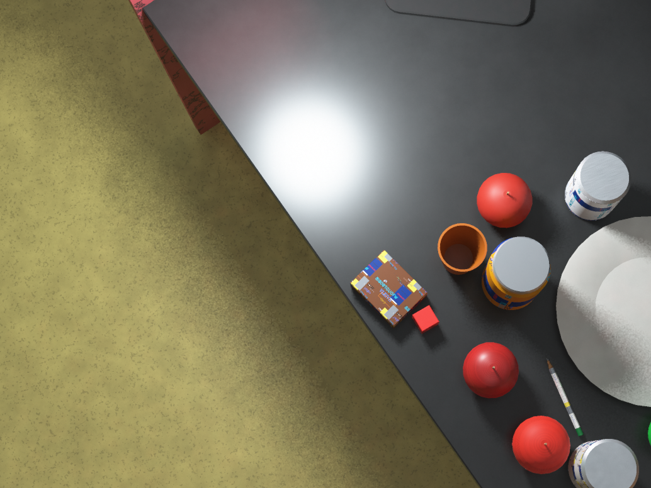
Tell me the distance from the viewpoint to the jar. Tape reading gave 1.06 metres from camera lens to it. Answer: It's 1.06 metres away.
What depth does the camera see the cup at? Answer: The camera is 1.16 metres from the cup.
